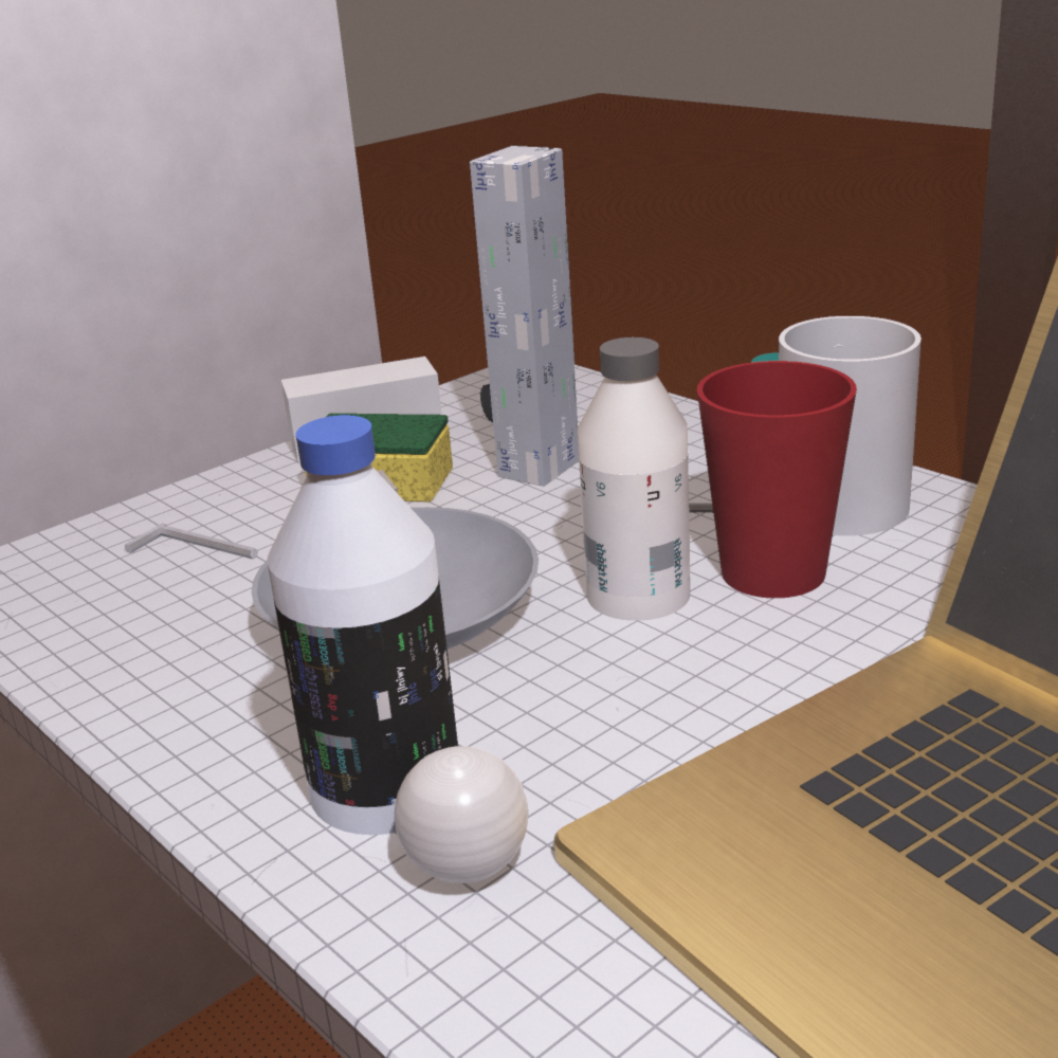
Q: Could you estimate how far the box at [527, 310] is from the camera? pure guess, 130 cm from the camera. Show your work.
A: Physical size ≈ 5.8 cm
Edge pixels: (484, 318), (571, 313)
Apparent size = √((571 - 484)² + (318 - 313)²) = 87 px
Focal length ≈ 1320 px
Distance = focal length · physical size / apparent size = 1320 · 5.8 / 87 = 88.0 cm
